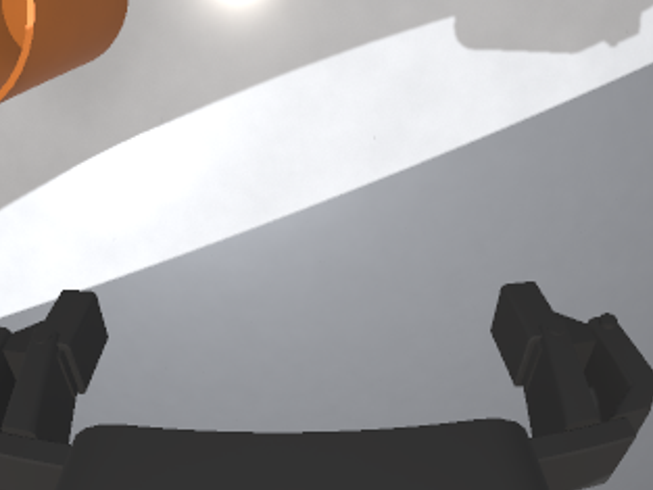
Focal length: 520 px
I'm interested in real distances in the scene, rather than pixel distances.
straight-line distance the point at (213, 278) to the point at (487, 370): 32 in.
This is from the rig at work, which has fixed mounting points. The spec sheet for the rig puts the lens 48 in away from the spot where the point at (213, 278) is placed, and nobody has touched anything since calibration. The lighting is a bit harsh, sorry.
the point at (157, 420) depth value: 58 in.
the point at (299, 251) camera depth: 47 in.
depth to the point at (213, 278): 48 in.
